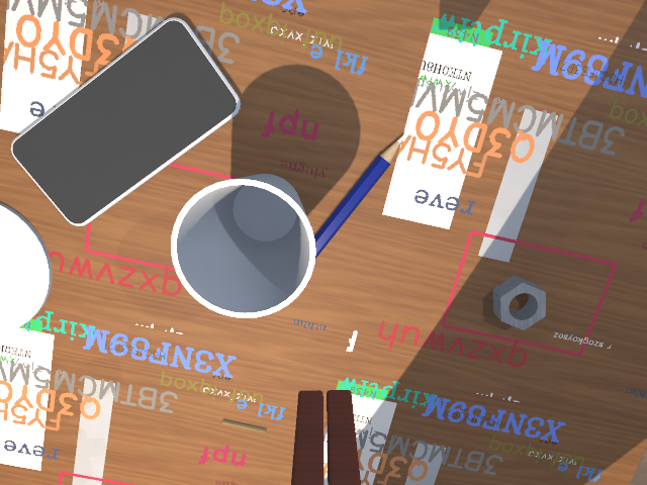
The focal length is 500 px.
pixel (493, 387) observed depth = 39.4 cm
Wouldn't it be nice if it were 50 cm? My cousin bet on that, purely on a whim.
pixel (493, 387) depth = 39.4 cm
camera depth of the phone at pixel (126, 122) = 33.2 cm
